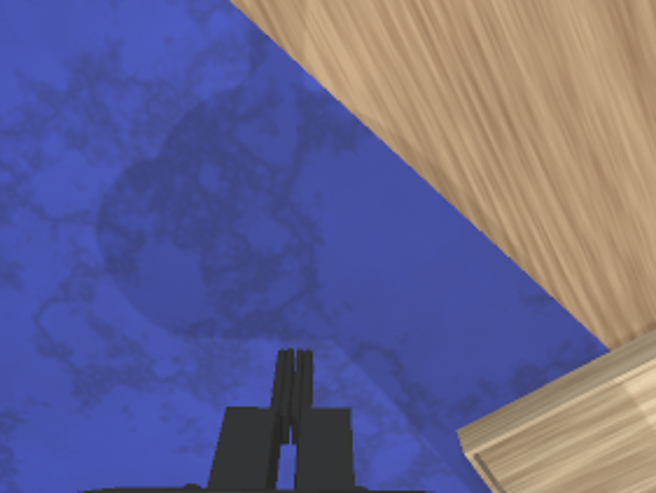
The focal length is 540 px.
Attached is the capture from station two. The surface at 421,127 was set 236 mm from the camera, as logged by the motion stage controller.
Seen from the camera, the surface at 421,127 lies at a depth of 236 mm.
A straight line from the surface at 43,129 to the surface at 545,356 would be 261 mm long.
